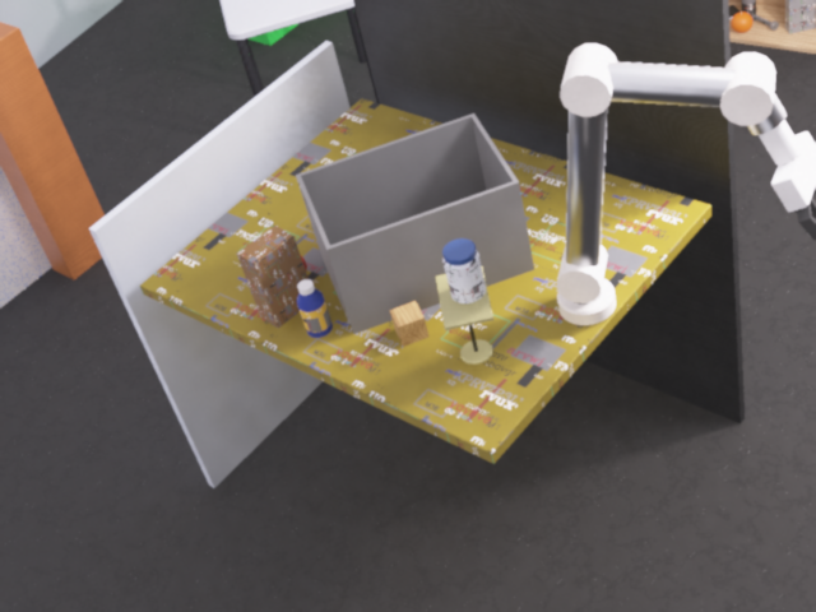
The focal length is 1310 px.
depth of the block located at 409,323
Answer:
About 2.47m.
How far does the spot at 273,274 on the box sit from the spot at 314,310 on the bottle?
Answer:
About 0.11m.
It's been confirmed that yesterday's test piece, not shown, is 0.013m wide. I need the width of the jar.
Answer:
About 0.06m.
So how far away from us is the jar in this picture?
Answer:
About 2.28m.
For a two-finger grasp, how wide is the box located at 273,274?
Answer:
About 0.11m.
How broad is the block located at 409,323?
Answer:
About 0.06m.
